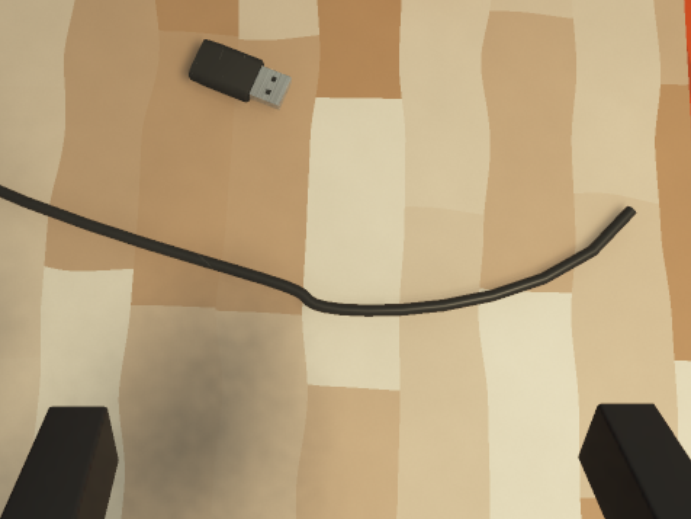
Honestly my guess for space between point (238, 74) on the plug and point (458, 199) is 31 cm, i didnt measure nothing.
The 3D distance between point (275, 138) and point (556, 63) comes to 10.8 cm.
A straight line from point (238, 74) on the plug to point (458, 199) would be 9.1 cm long.
